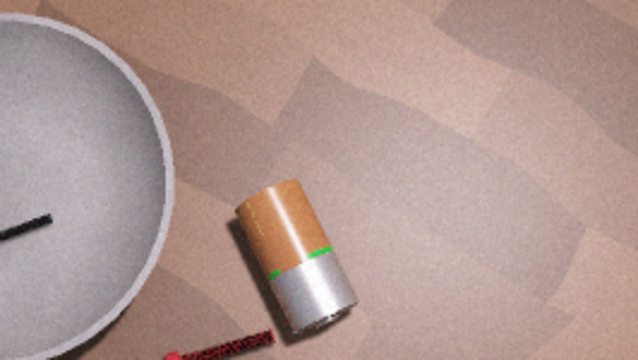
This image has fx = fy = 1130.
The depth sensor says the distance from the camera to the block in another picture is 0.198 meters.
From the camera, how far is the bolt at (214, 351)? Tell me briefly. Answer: The bolt at (214, 351) is at a depth of 0.411 meters.
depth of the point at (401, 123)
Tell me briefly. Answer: The z-distance from the camera to the point at (401, 123) is 0.437 meters.
